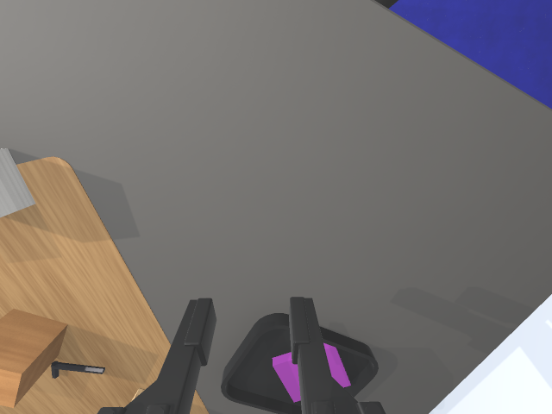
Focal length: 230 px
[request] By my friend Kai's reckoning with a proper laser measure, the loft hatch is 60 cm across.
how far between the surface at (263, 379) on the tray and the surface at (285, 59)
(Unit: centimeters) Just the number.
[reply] 27.3
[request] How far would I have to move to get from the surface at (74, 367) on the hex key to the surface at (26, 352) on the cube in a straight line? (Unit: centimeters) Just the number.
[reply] 5.7
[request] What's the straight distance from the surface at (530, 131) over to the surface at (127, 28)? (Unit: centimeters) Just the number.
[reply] 25.7
